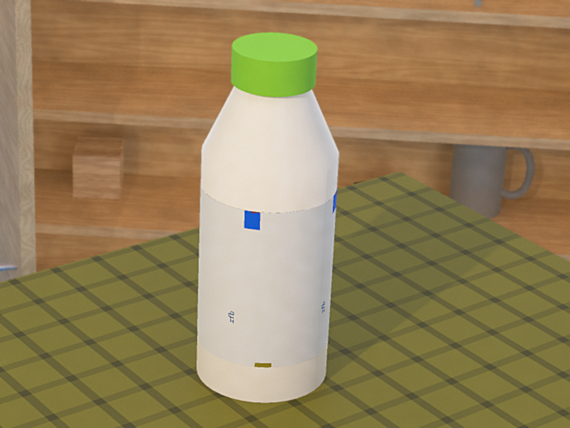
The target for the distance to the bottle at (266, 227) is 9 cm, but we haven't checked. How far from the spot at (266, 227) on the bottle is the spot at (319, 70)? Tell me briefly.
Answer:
They're about 155 cm apart.
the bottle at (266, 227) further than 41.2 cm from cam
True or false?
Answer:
true
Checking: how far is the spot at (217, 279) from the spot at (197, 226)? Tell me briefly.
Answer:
That's roughly 146.5 cm.
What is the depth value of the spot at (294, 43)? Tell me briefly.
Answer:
61.8 cm from the camera.
